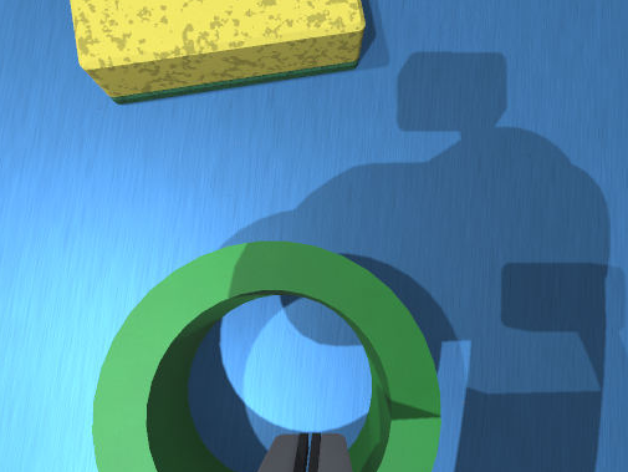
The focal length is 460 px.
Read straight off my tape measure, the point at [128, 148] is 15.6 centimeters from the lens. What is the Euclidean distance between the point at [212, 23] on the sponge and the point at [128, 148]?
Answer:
4.9 centimeters
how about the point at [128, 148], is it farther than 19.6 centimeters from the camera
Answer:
No
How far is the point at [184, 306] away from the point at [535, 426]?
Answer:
11.6 centimeters
